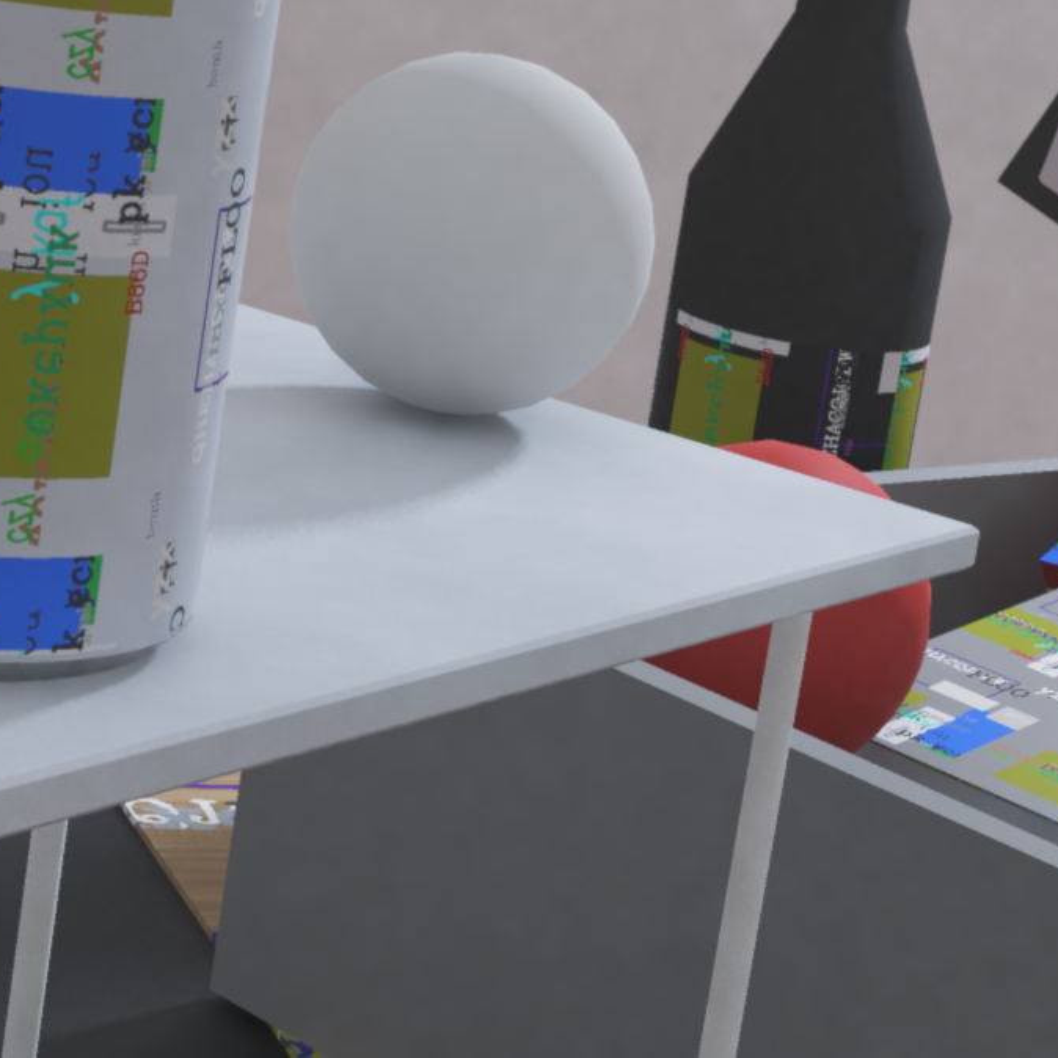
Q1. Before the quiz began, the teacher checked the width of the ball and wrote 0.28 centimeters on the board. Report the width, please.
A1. 0.28 centimeters can't be right. It looks like about 6 centimeters.

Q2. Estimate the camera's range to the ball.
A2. 68 centimeters.

